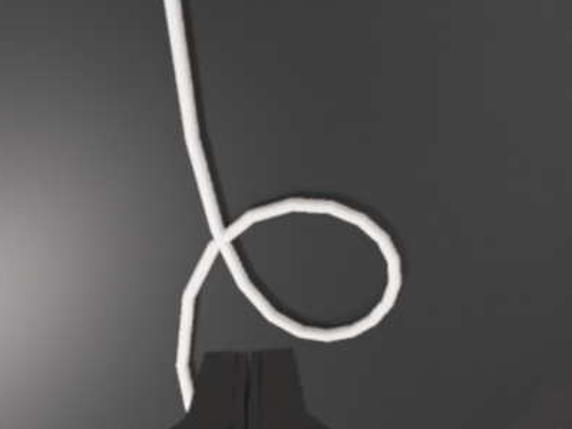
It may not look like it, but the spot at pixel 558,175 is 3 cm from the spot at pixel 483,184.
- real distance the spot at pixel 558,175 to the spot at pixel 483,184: 3 cm.
